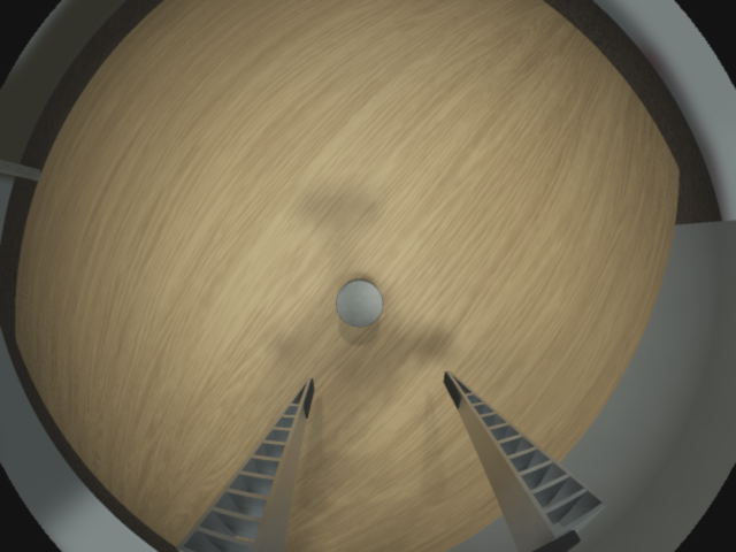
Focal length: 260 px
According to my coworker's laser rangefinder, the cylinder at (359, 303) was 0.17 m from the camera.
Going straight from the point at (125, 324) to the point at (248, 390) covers 0.17 m.
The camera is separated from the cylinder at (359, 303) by 0.17 m.
